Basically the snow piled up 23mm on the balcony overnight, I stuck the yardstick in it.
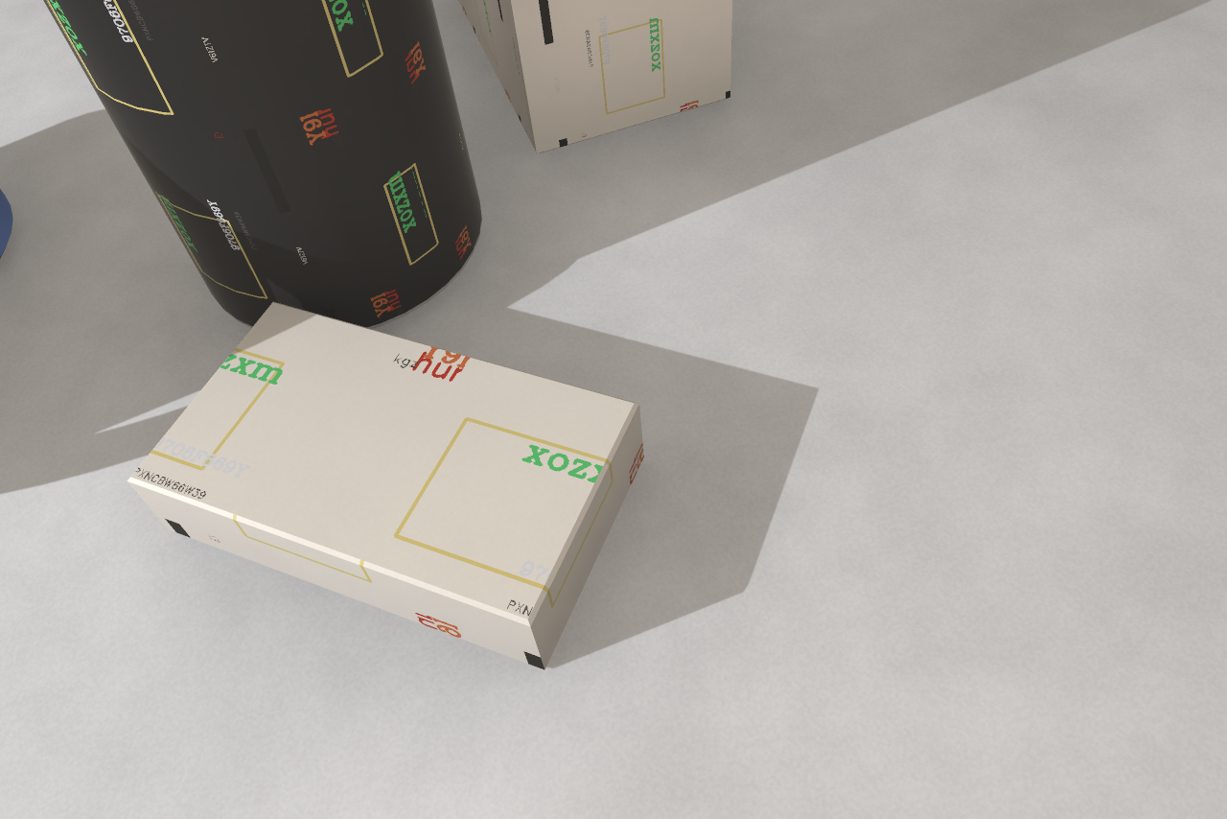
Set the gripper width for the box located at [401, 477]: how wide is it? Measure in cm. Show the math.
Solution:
Depth ≈ 20.4 cm
Endpoints: (339, 593), (431, 346)
Span in pixels = sqrt((431 - 339)^2 + (593 - 346)^2) = 264 px
Focal length ≈ 980 px
Actual span = depth * span in pixels / focal length = 20.4 * 264 / 980 = 5.5 cm
